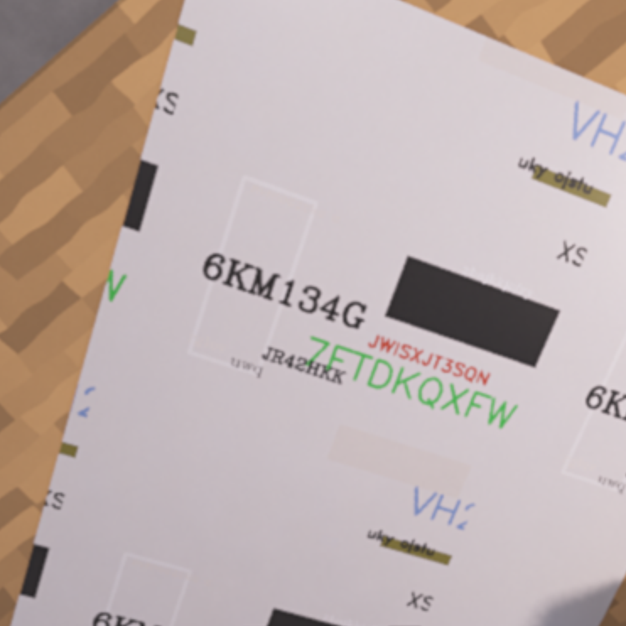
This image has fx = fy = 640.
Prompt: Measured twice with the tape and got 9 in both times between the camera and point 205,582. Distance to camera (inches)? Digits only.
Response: 9

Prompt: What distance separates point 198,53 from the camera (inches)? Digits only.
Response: 8

